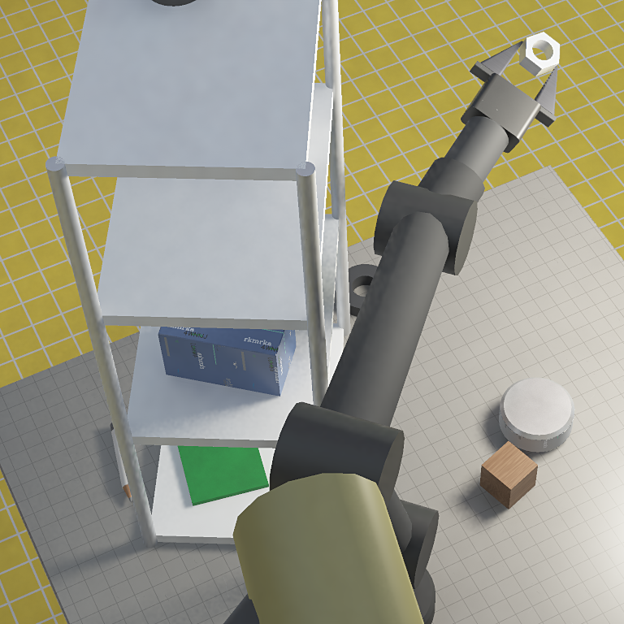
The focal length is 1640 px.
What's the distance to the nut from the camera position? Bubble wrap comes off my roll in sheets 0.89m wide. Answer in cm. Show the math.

Physical size ≈ 4.3 cm
Edges: (523, 42), (555, 66)
Size in pixels = √((555 − 523)² + (66 − 42)²) = 40 px
Depth = focal length × physical size / size in pixels = 1640 × 4.3 / 40 = 176.3 cm
